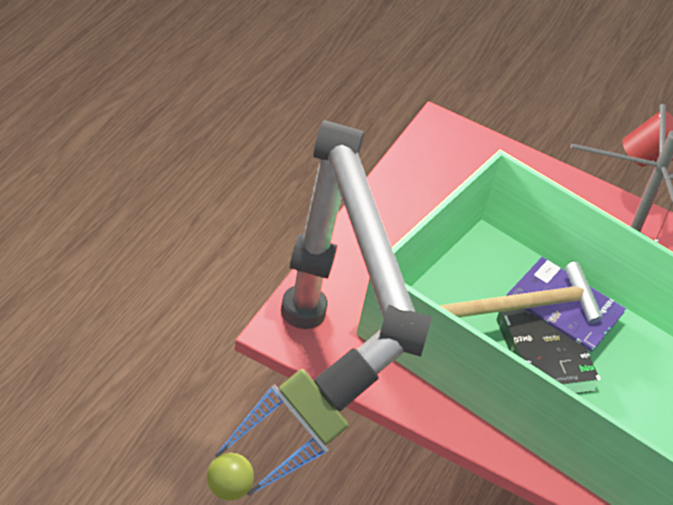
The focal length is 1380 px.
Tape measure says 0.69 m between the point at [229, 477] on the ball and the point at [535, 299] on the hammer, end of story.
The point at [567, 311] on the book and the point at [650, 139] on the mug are 0.36 m apart.
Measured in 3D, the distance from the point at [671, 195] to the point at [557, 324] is 0.3 m.
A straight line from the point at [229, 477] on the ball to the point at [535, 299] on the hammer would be 0.69 m long.
